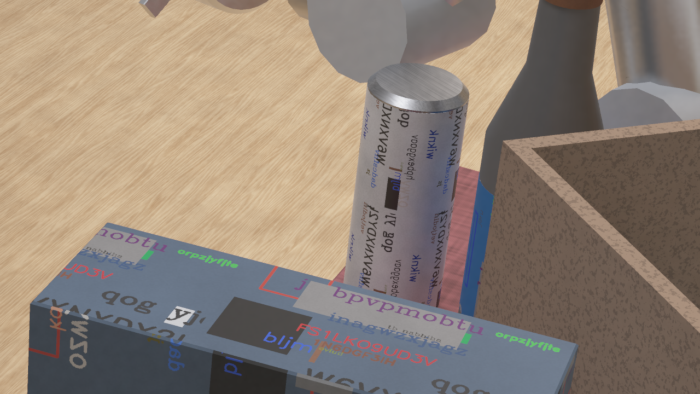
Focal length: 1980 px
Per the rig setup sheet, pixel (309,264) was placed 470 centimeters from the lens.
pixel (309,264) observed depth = 470 centimeters
